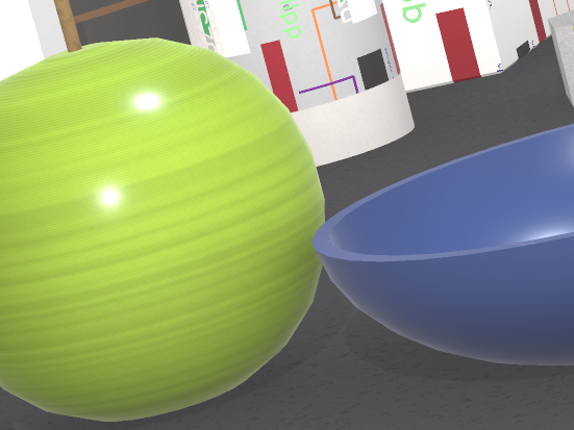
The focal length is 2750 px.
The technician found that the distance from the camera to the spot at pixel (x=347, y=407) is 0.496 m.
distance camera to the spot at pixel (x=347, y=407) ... 0.496 m.
